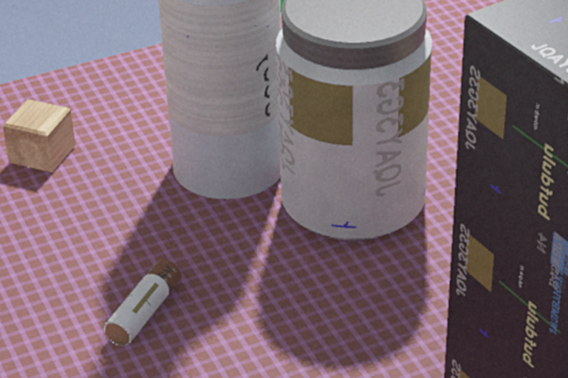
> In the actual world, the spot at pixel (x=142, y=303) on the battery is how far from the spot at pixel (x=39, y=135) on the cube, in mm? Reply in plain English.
Roughly 137 mm.
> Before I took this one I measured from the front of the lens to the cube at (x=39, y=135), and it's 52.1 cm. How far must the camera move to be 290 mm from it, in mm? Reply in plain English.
That comes to 231 mm.
